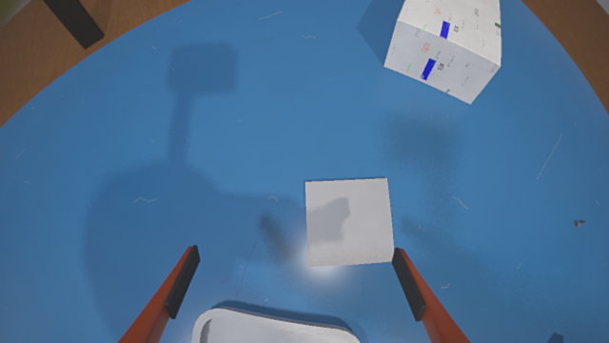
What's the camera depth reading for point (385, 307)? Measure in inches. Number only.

7.1

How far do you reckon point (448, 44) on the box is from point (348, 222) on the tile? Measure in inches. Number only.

6.2

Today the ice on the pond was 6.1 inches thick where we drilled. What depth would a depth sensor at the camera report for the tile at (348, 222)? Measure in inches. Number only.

7.8

